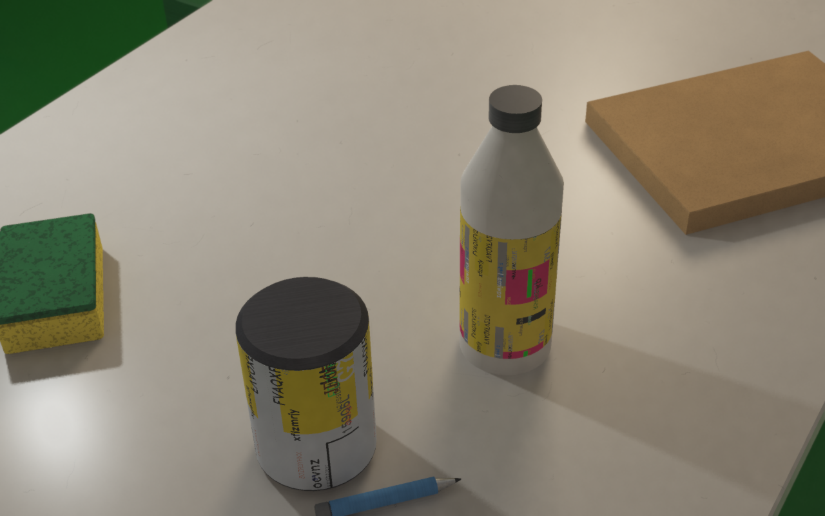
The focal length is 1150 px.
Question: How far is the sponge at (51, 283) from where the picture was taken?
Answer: about 778 mm

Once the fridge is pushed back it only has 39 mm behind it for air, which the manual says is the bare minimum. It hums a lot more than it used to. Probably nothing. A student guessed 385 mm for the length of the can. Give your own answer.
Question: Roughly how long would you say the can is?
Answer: about 125 mm

